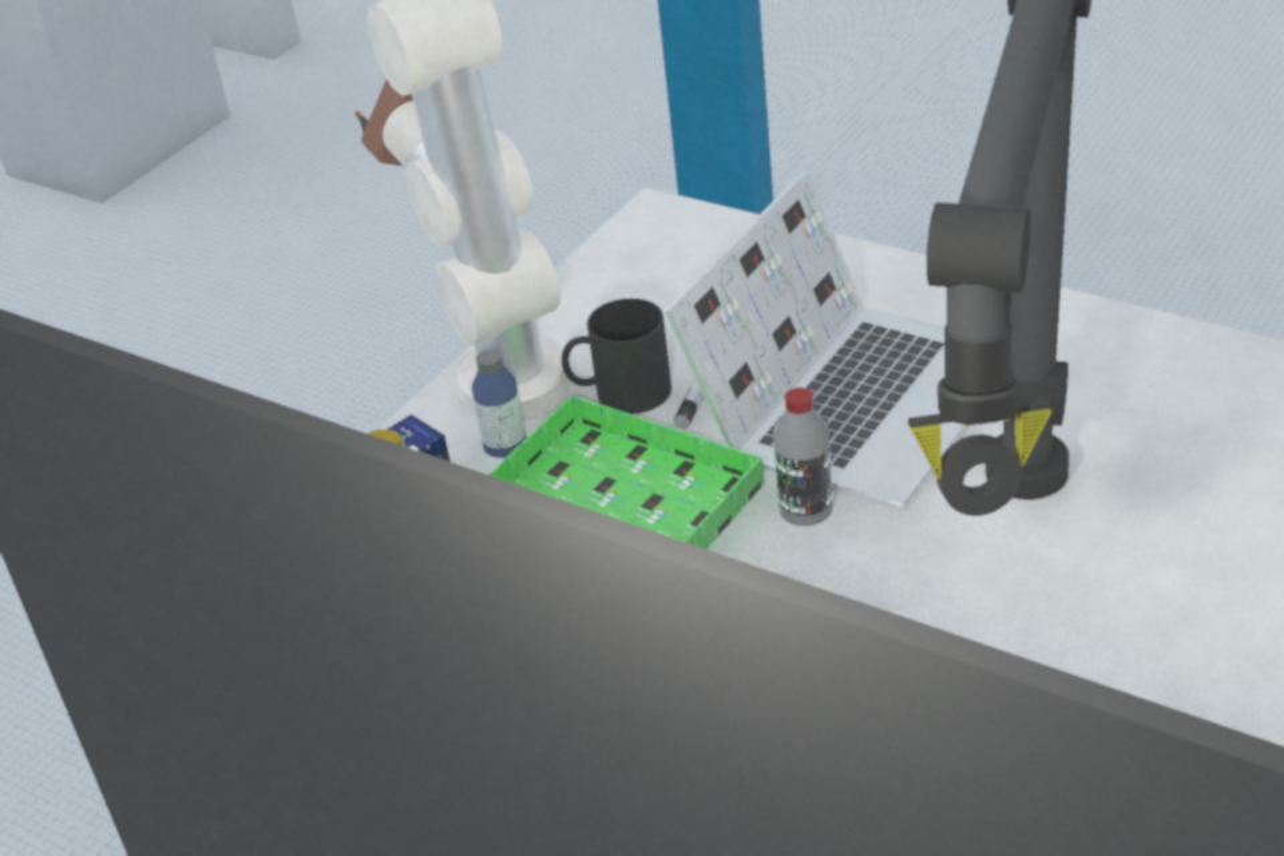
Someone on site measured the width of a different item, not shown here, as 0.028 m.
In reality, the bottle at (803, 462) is 0.06 m wide.
